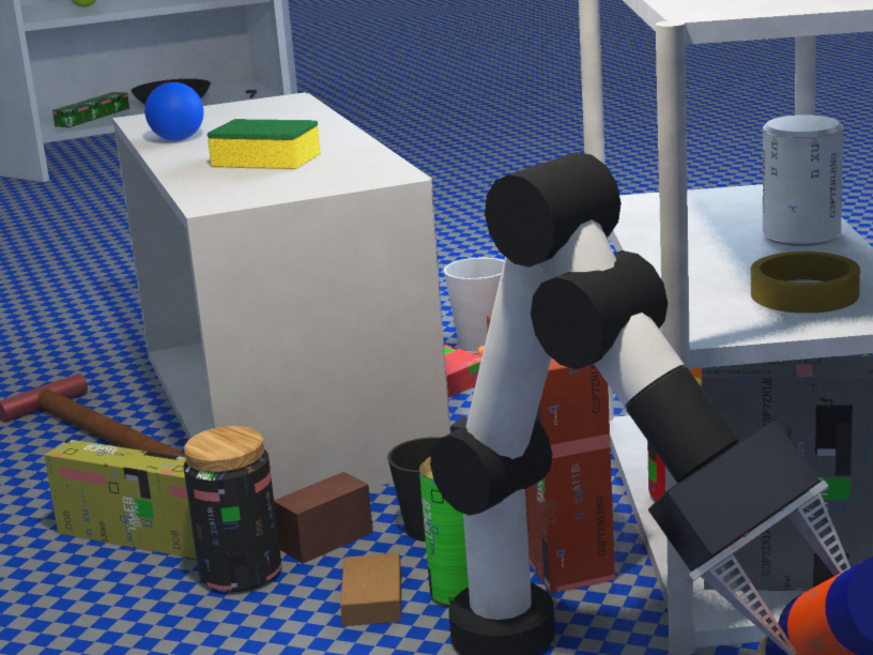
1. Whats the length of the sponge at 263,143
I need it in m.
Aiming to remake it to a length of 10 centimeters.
The span of the sponge at 263,143 along its longest direction is 0.12 m.
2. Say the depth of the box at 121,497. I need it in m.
The z-distance from the camera to the box at 121,497 is 1.5 m.
